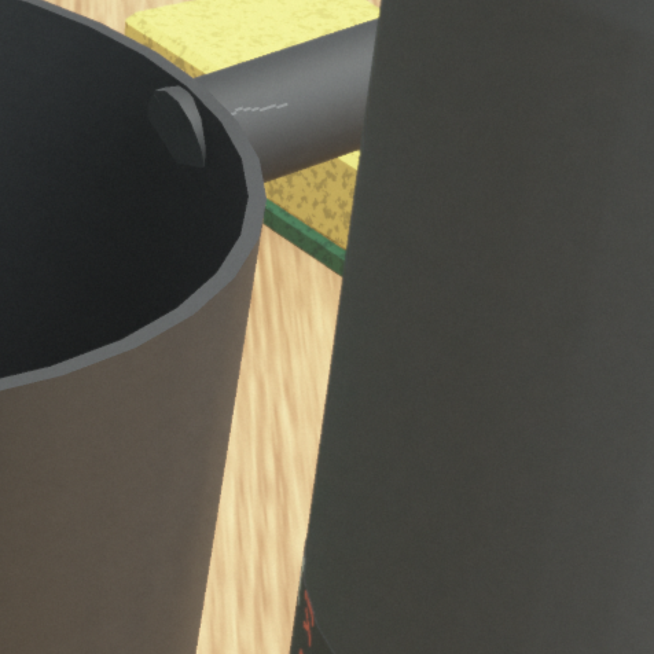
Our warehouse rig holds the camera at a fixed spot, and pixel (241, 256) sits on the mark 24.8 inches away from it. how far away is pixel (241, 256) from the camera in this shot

24.8 inches

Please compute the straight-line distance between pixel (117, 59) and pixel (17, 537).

6 inches

